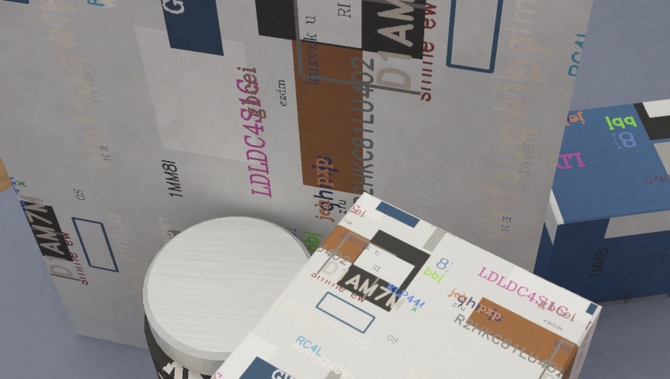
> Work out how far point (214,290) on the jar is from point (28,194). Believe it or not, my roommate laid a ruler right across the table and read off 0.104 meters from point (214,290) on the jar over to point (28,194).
0.104 meters
